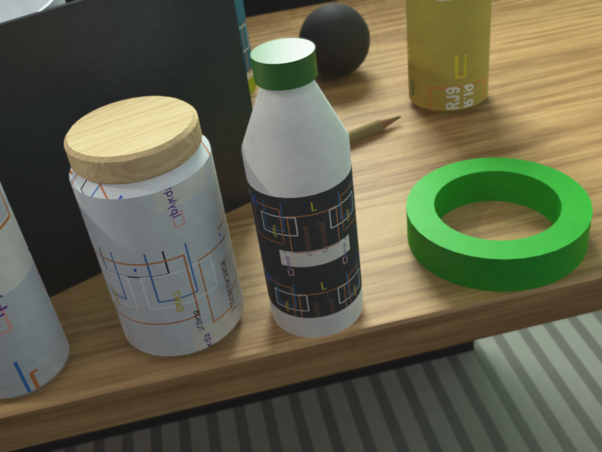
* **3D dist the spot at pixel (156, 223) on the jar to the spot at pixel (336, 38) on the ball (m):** 0.35
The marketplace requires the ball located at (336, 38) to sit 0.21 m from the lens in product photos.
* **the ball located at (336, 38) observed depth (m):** 0.63
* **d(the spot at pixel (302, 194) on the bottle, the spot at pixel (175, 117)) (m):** 0.07
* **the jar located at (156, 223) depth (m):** 0.34
